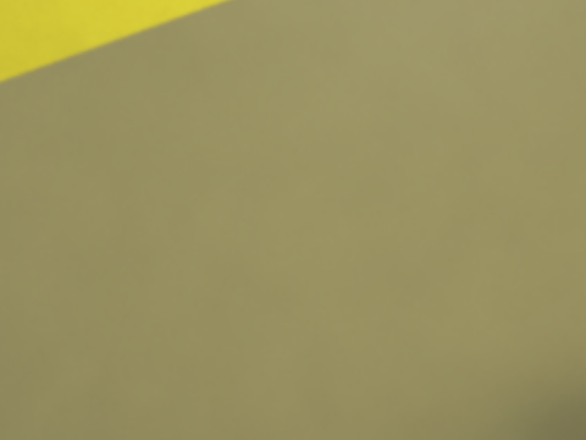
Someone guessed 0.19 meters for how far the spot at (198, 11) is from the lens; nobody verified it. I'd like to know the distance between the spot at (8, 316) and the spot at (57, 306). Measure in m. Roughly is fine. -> approximately 0.01 meters
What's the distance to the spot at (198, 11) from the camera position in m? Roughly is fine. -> approximately 0.23 meters
